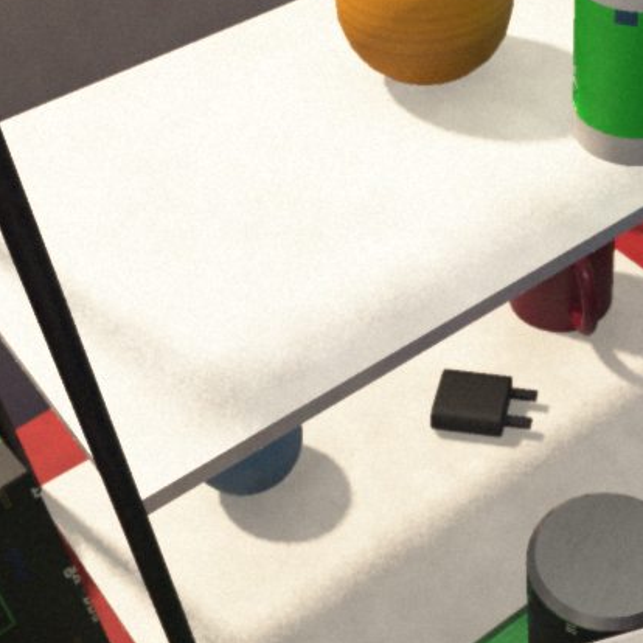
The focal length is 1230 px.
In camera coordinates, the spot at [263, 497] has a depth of 726 millimetres.
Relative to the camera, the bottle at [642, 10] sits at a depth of 472 millimetres.
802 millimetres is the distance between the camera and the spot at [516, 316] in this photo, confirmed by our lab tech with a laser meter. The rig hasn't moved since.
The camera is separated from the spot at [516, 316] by 802 millimetres.
